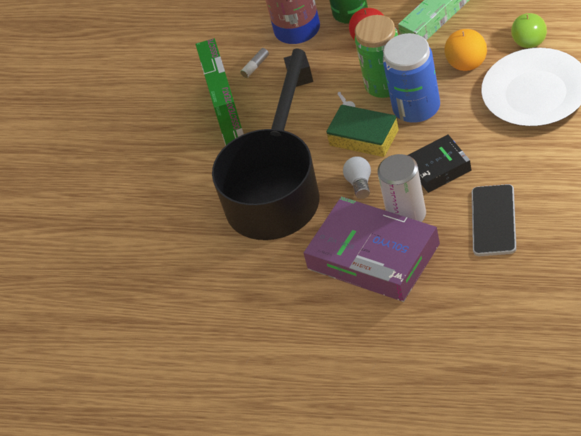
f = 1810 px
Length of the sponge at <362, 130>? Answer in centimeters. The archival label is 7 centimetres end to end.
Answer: 11 centimetres
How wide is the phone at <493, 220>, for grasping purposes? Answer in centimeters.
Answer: 7 centimetres
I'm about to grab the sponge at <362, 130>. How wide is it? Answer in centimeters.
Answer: 8 centimetres
